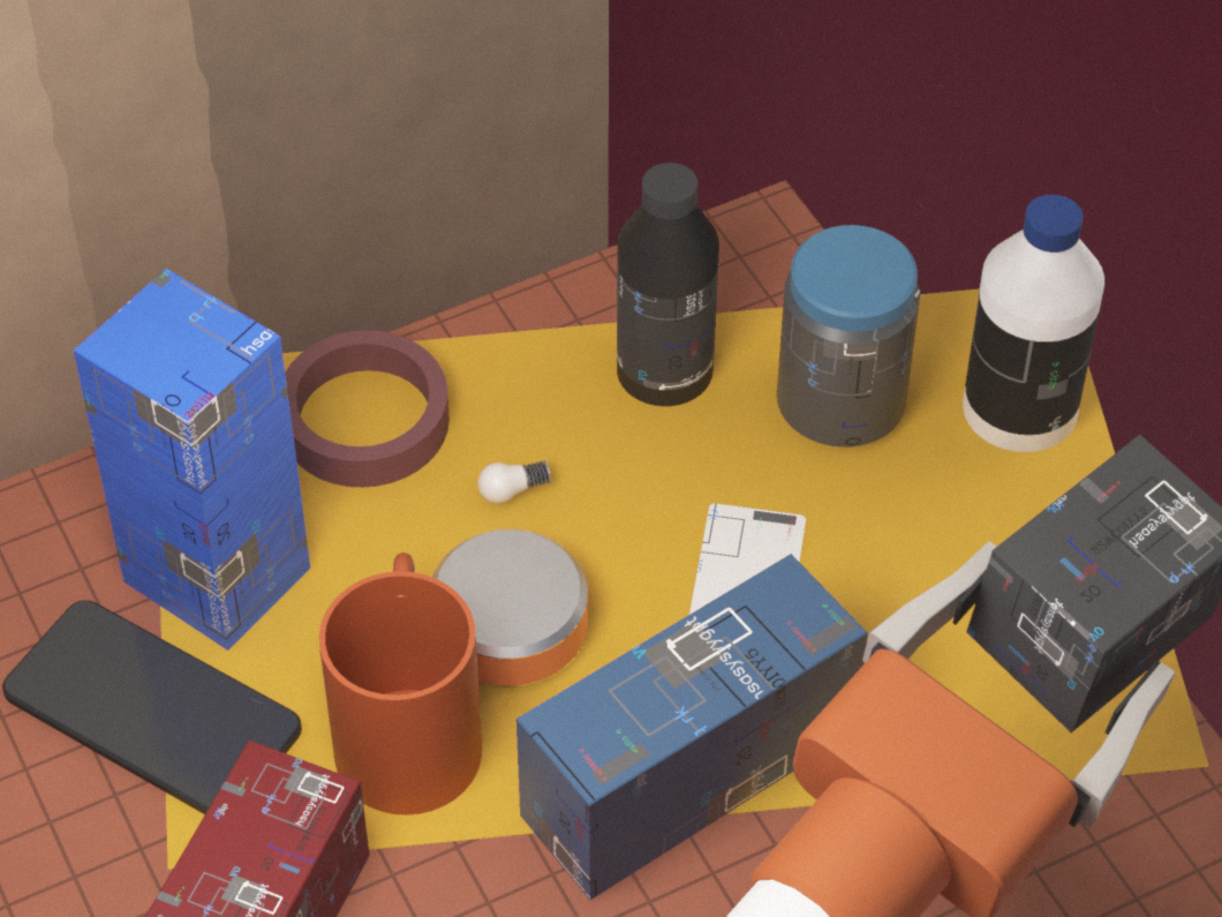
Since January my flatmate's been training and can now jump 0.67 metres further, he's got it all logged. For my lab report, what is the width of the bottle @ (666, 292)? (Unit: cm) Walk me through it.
Depth ≈ 158.7 cm
Edges: (617, 284), (716, 284)
Span in pixels = 716 - 617 = 99 px
Focal length ≈ 2870 px
Real span = depth × span in pixels / focal length = 158.7 × 99 / 2870 = 5.5 cm
